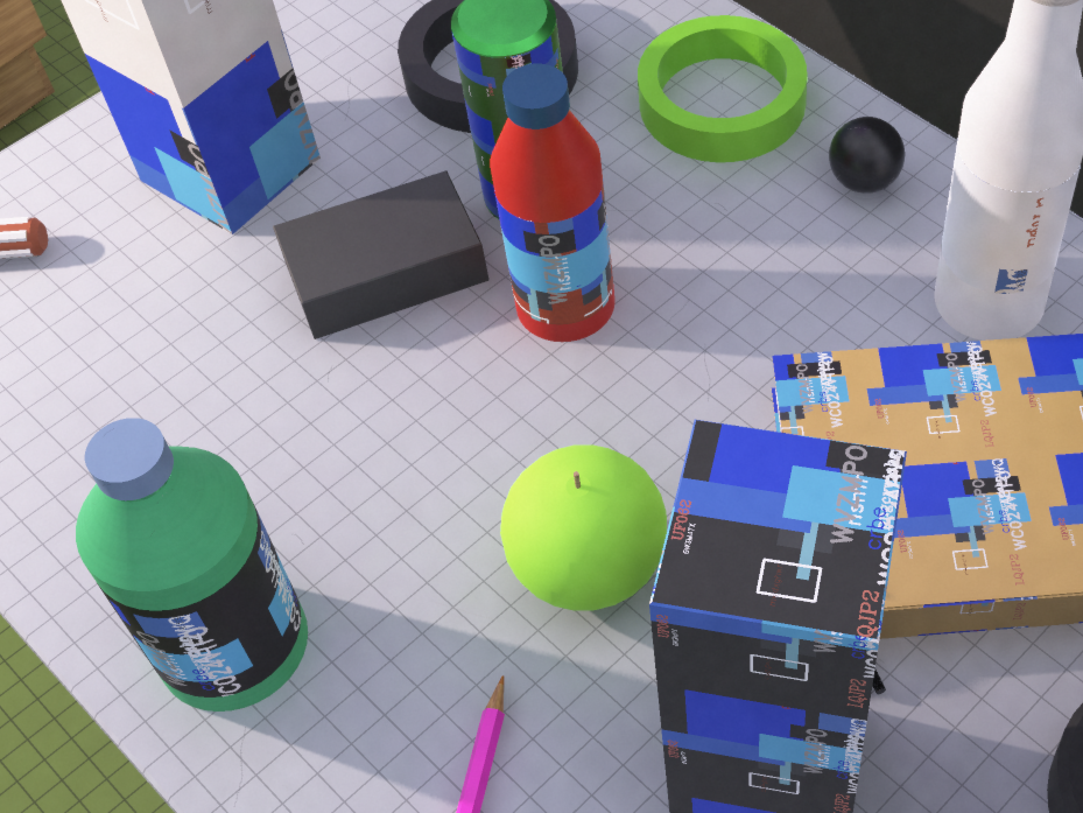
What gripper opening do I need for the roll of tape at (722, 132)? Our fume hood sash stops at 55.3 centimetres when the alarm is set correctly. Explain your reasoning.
Distance from the camera ≈ 92.4 cm
Edge pixels: (638, 88), (806, 88)
Size in pixels = 806 − 638 = 168 px
Focal length ≈ 1590 px
Physical size = distance from the camera × size in pixels ÷ focal length = 92.4 × 168 ÷ 1590 = 9.8 cm
